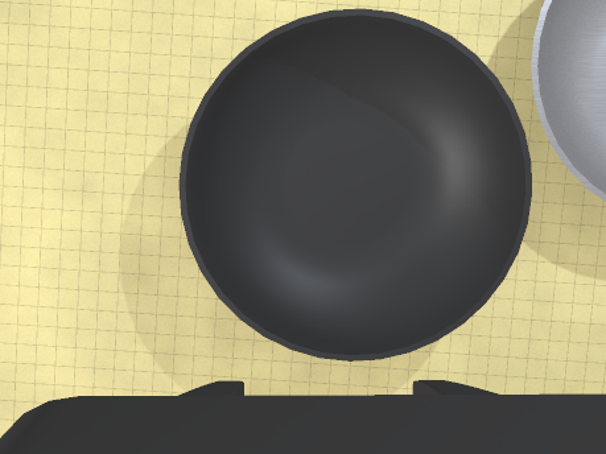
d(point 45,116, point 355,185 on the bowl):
17 centimetres
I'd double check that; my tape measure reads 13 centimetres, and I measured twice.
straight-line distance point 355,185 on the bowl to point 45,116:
13 centimetres
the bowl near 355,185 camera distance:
26 centimetres
